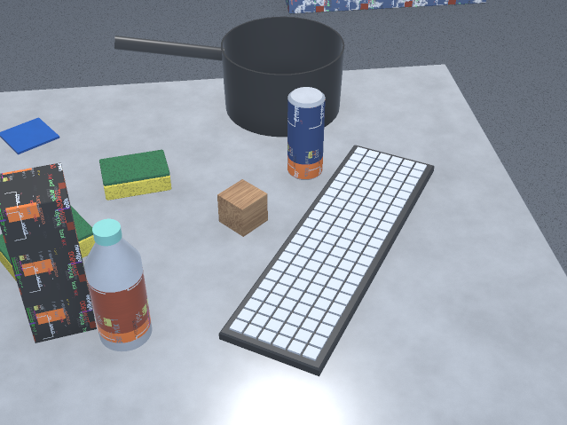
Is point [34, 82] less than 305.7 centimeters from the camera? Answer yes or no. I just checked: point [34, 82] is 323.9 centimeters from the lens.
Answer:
no
